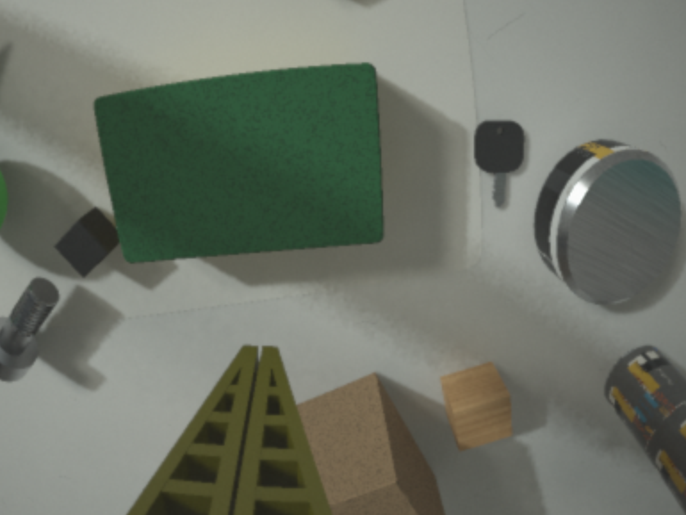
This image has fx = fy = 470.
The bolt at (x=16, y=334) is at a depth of 21.4 centimetres.
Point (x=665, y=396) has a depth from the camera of 23.4 centimetres.
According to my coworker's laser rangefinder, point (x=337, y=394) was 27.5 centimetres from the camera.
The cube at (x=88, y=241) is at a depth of 20.9 centimetres.
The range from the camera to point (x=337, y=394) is 27.5 centimetres.
